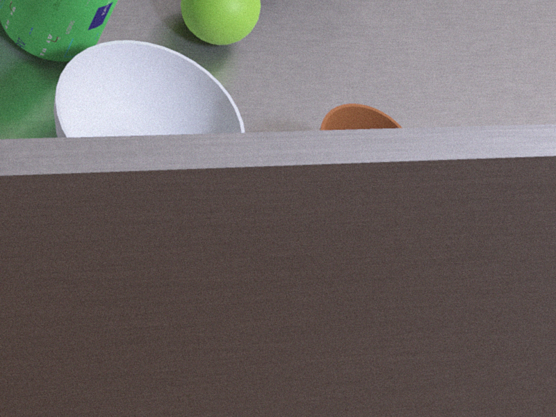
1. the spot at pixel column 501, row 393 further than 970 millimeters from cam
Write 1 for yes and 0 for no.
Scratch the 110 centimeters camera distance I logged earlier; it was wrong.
1
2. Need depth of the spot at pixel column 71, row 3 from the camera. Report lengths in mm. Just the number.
1771
